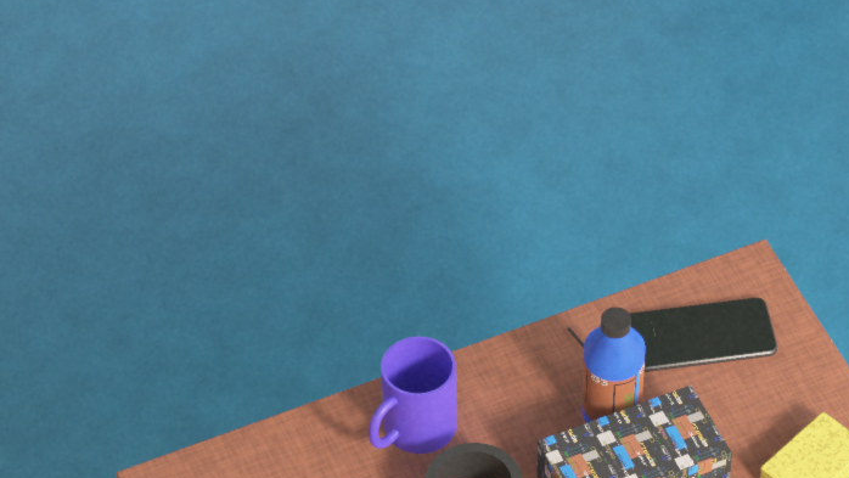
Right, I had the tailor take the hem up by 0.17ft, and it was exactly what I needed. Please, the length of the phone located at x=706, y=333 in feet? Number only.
0.4
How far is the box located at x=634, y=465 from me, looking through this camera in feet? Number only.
10.2
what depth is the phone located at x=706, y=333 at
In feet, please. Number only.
10.8
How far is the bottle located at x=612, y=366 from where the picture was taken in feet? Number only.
10.3
